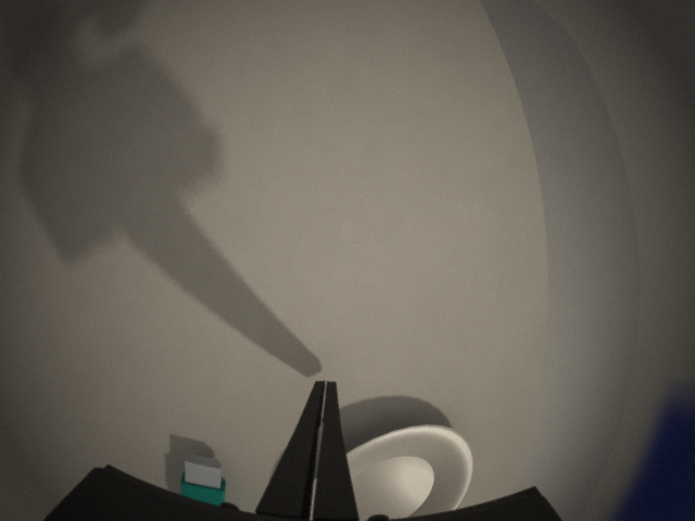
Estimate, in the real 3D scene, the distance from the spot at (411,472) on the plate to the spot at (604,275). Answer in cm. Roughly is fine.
Roughly 276cm.
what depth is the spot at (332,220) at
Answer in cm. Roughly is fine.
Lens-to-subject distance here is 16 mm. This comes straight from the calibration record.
About 16cm, going by the photo. Is 16 mm a typo?
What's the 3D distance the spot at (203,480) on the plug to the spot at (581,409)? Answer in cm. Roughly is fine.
Somewhere around 283cm.
